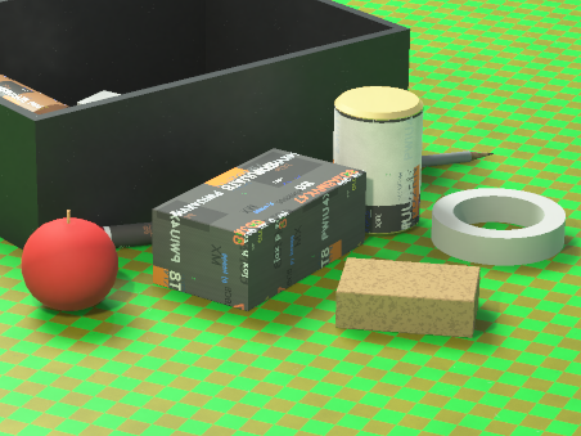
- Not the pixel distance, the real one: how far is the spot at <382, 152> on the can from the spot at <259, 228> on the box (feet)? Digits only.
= 0.6
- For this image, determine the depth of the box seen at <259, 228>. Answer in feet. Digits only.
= 5.9
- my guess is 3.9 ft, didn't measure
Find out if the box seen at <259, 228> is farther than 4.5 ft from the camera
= yes
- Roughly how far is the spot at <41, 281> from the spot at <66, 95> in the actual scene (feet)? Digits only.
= 1.6
